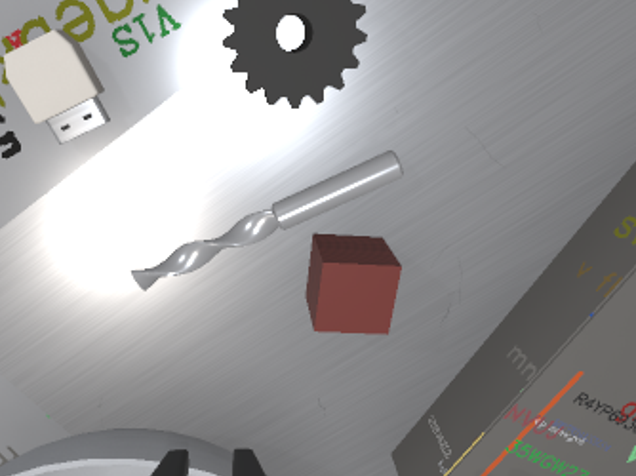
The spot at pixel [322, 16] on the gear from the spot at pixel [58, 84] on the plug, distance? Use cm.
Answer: 9
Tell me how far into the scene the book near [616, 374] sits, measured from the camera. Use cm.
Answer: 21.2
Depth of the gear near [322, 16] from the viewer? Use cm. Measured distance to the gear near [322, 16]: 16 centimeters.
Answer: 16
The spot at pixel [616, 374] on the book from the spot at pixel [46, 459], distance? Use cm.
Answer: 21.7
